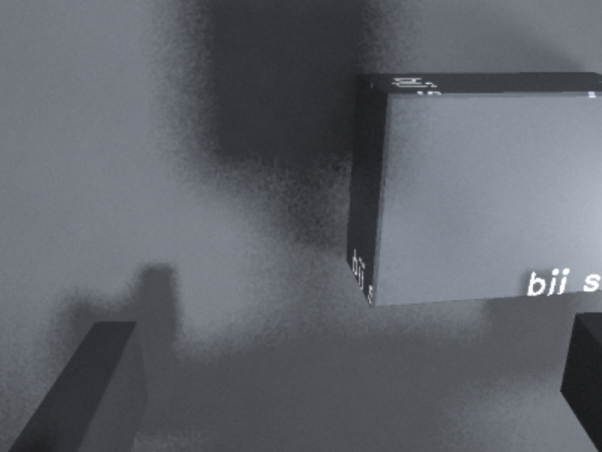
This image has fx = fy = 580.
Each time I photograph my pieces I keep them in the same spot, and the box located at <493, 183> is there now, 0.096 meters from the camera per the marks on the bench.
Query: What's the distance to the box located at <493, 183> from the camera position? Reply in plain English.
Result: The range from the camera to the box located at <493, 183> is 0.096 meters.
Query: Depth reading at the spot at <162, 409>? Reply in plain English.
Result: In camera coordinates, the spot at <162, 409> has a depth of 0.128 meters.
